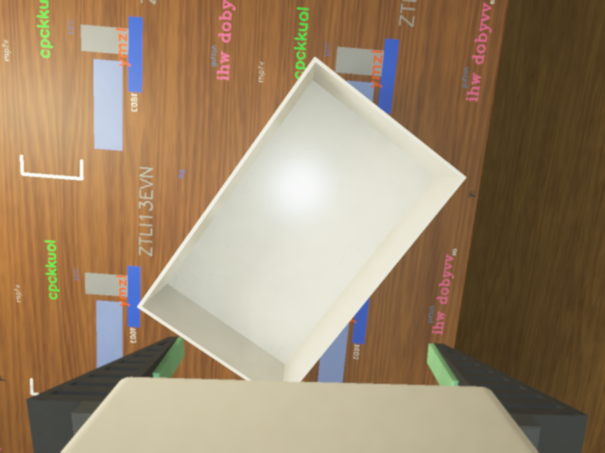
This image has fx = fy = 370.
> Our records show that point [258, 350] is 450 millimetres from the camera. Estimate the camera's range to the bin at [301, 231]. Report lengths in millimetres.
436 millimetres from the camera.
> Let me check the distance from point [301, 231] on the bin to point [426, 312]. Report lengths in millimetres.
I get 187 millimetres.
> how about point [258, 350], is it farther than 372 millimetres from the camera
yes
